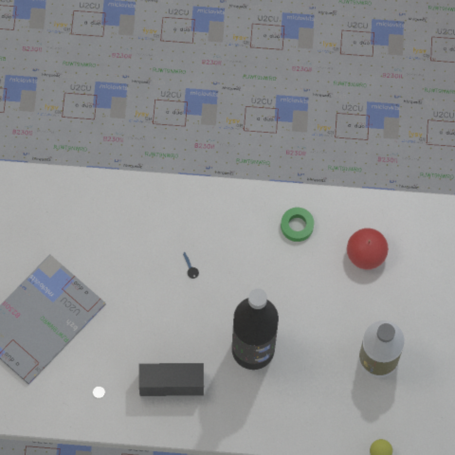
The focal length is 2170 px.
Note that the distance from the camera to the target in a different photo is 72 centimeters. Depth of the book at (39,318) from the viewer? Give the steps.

Real size ≈ 19.7 cm
Opposite edges: (1, 358), (77, 278)
Apparent size = √((77 − 1)² + (358 − 278)²) = 110 px
Distance = focal length × real size ÷ apparent size = 2170 × 19.7 ÷ 110 = 388.6 cm
